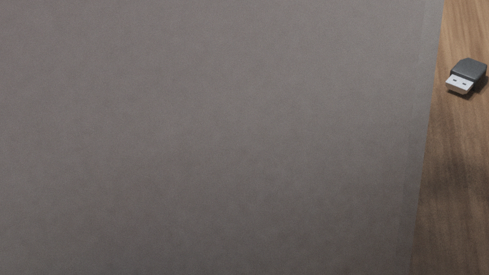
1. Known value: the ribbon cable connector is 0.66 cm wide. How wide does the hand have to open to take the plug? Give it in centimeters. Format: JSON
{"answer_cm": 2}
